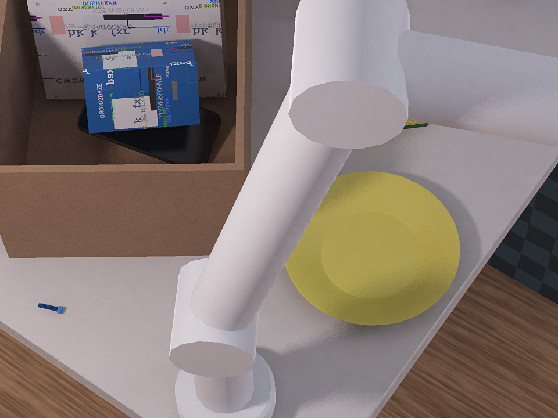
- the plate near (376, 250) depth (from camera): 146.3 centimeters.
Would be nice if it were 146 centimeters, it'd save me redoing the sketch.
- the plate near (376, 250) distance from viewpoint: 146.3 centimeters.
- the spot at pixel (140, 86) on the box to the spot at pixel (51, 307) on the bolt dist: 25.1 centimeters.
